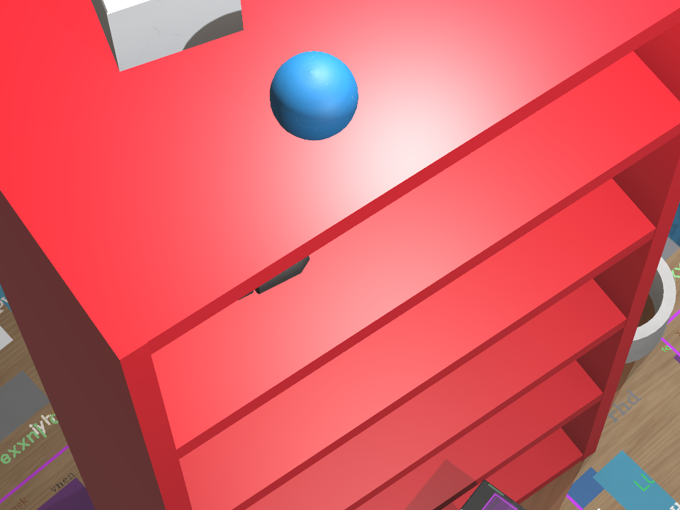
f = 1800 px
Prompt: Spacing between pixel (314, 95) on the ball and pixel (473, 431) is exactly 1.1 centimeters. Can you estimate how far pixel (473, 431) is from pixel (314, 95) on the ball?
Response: I think there's been a mix-up: it looks like 58.6 centimeters, not 1.1 centimeters.

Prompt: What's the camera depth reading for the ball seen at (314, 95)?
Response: 78.6 centimeters.

